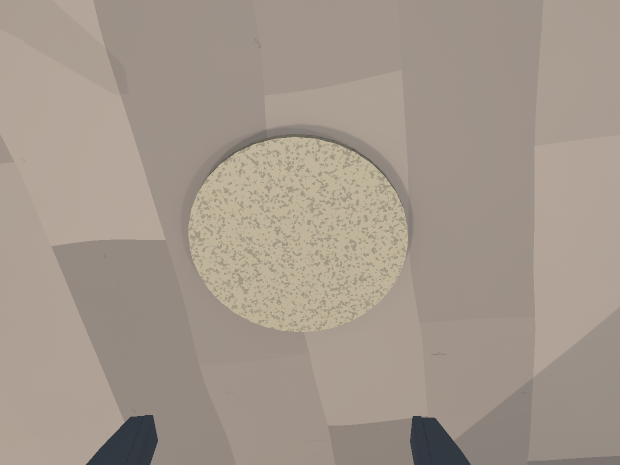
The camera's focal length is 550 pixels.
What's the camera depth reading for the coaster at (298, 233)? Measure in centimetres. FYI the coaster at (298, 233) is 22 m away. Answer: Roughly 22.4 centimeters. The 22 m figure must have the wrong number or unit.
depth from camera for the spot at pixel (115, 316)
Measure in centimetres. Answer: 25 centimeters
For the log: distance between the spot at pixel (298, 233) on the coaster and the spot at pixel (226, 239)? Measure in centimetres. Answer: 3 centimeters
